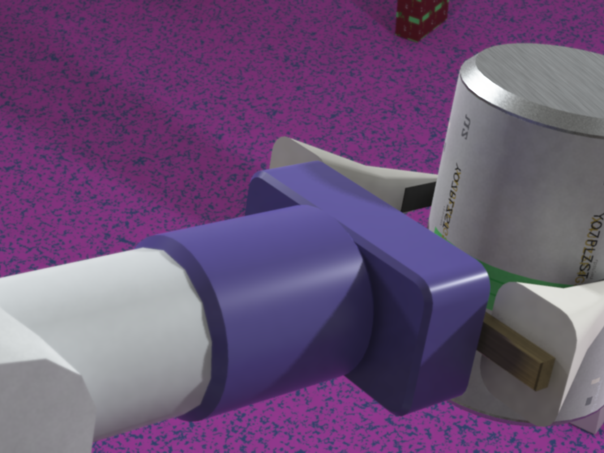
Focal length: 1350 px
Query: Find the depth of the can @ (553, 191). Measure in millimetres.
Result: 405 millimetres.
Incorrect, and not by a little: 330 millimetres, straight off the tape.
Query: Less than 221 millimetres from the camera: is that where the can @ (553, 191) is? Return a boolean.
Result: False
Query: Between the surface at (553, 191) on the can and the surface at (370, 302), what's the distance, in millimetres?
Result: 59 millimetres.
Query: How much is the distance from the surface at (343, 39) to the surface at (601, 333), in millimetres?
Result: 1936 millimetres.
